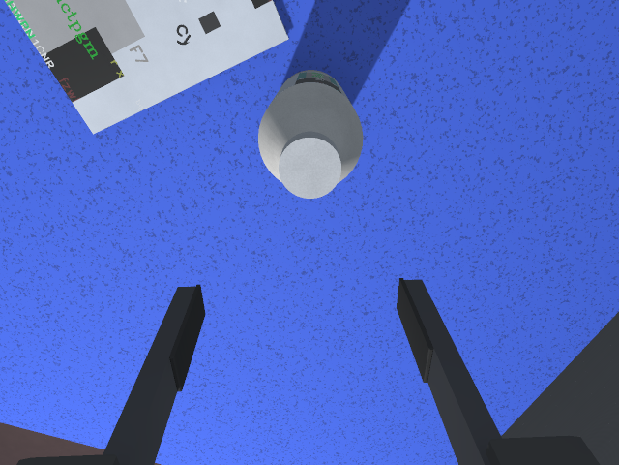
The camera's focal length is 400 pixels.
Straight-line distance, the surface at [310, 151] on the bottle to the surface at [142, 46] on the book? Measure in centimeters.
about 22.9 cm

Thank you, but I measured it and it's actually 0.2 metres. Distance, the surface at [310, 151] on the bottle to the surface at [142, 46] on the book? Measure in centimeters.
20 cm

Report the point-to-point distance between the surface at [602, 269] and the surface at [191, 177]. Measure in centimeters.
about 38.7 cm

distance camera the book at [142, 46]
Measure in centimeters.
about 28.5 cm

